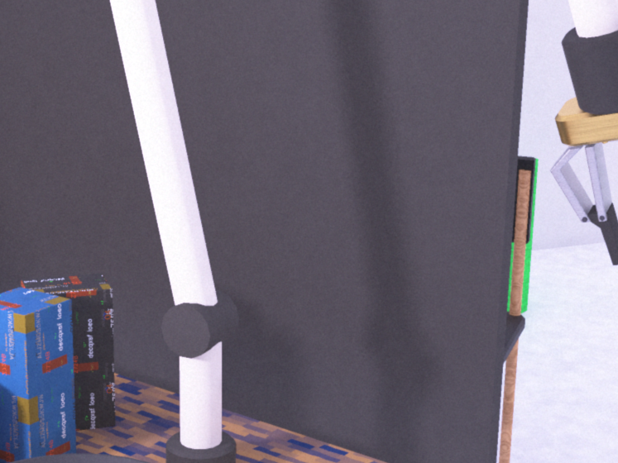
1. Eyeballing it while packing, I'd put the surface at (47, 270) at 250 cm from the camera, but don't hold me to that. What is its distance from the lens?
approx. 176.4 cm
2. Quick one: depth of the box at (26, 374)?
approx. 121.1 cm
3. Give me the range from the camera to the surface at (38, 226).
approx. 175.8 cm
